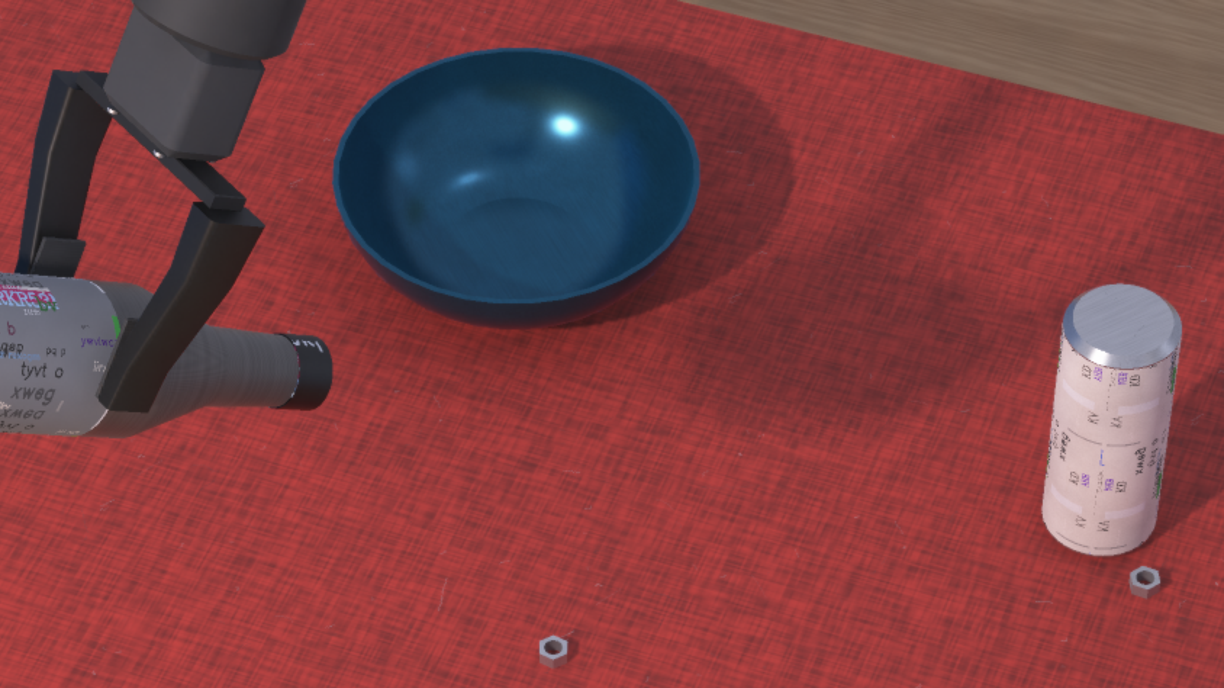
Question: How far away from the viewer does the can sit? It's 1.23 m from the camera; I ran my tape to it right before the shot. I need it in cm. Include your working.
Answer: Distance from the camera ≈ 123.0 cm (given)
There's nothing to calculate: the depth is 123.0 cm.
